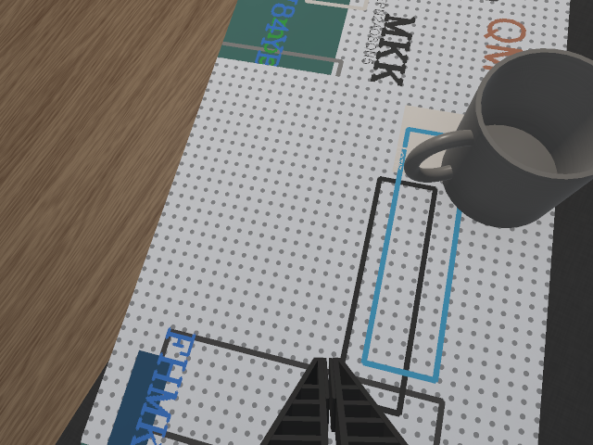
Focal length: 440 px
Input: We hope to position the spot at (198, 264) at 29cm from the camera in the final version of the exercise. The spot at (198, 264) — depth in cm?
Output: about 32.9 cm
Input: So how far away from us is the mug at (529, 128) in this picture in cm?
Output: about 33.3 cm
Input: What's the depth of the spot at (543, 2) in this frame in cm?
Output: about 38 cm
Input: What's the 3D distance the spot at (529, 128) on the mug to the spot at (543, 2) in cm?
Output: about 13.3 cm
